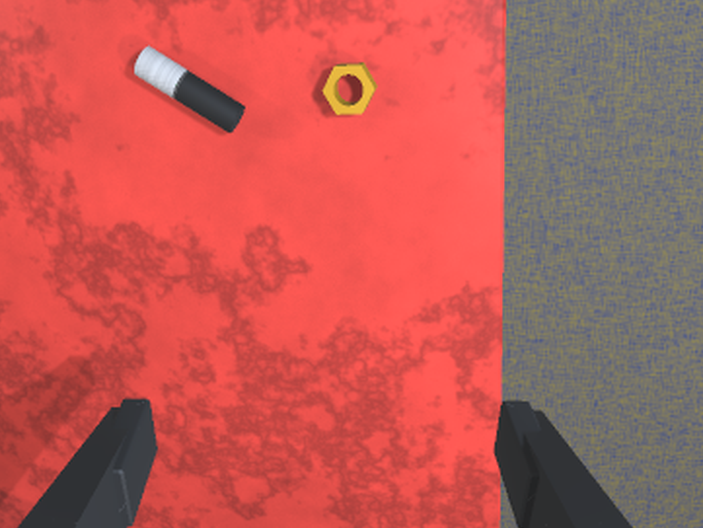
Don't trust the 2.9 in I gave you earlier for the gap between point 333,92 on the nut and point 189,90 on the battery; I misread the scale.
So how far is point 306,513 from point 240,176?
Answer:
10.6 in
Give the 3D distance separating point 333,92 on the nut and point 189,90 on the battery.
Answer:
3.3 in
